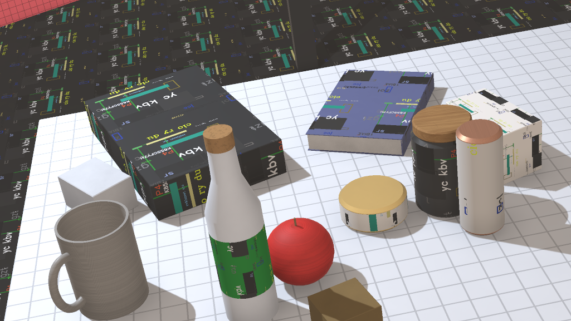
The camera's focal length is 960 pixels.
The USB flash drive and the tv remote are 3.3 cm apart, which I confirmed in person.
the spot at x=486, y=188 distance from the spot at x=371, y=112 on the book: 31.8 cm
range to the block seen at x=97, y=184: 127.1 cm
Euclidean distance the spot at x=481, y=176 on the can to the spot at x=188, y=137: 43.5 cm
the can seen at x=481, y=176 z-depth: 109.4 cm
